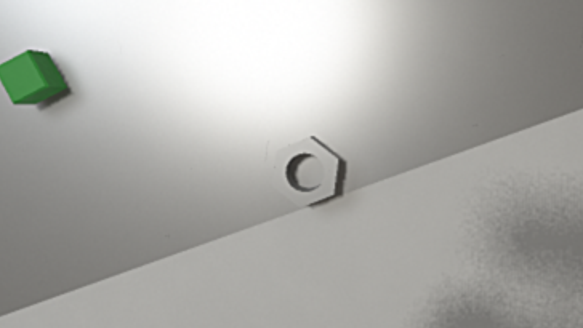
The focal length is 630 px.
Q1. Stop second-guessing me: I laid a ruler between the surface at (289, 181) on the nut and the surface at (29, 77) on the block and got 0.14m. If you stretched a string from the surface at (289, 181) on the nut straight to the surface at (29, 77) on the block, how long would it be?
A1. 0.14m.

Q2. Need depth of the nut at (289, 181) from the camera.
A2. 0.33m.

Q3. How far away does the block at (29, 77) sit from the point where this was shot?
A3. 0.337m.

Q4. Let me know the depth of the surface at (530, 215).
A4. 0.327m.

